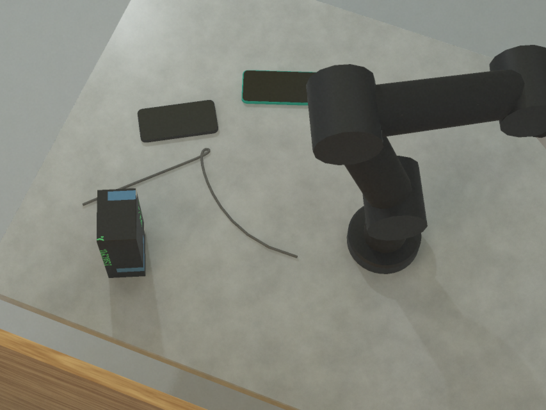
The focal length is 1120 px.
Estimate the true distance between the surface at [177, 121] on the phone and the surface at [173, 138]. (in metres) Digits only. 0.03
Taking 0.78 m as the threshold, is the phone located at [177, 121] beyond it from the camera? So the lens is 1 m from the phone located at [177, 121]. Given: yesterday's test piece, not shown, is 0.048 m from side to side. yes
